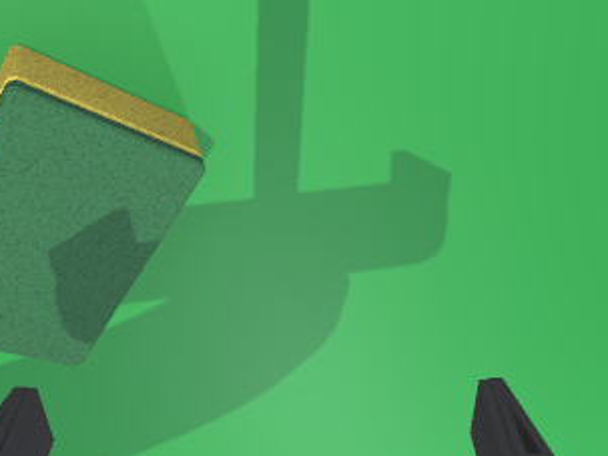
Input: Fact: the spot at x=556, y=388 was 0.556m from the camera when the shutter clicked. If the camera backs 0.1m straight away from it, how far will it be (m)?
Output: Going by the figure you gave, it's 0.656m.
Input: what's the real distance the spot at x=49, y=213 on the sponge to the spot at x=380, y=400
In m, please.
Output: It comes to 0.299m.
